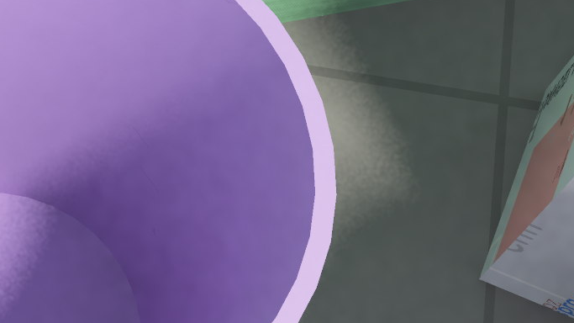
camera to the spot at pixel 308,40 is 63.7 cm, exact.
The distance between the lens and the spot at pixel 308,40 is 63.7 cm.
